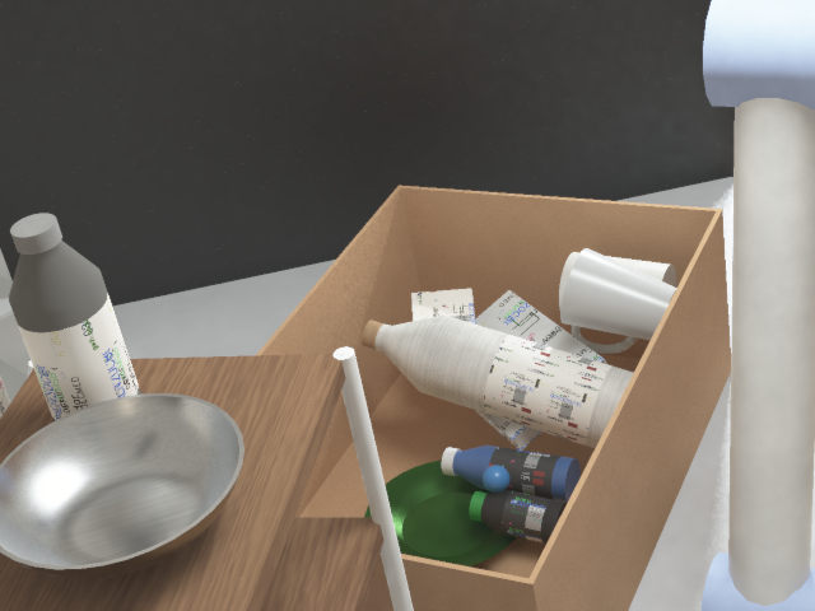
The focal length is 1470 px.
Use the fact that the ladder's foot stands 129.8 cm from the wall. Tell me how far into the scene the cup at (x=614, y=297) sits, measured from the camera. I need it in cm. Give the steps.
Actual size ≈ 10.1 cm
Edge pixels: (568, 282), (658, 322)
Size in the image = √((658 − 568)² + (322 − 282)²) = 98 px
Distance from the camera = focal length × actual size ÷ size in the image = 1470 × 10.1 ÷ 98 = 151.5 cm
